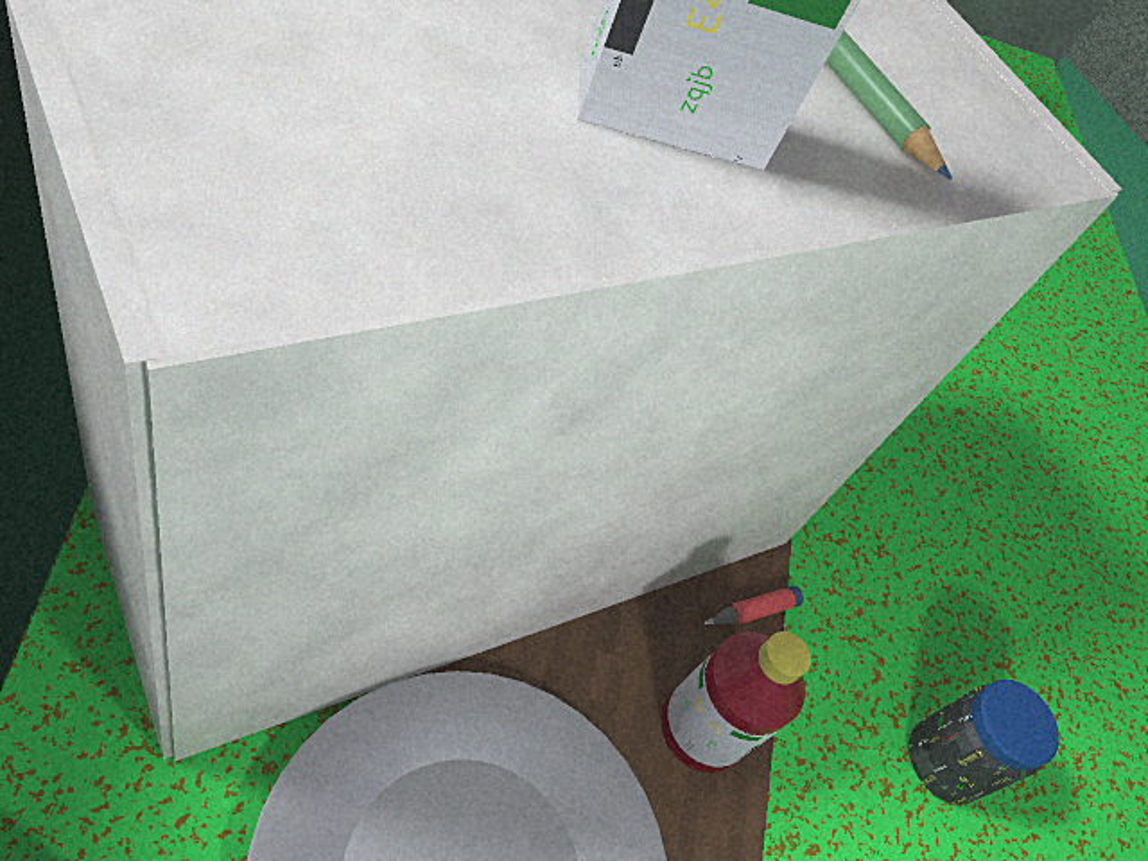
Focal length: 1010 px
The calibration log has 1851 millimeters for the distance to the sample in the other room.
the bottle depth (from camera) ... 649 millimeters
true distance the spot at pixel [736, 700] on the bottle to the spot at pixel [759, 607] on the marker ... 161 millimeters
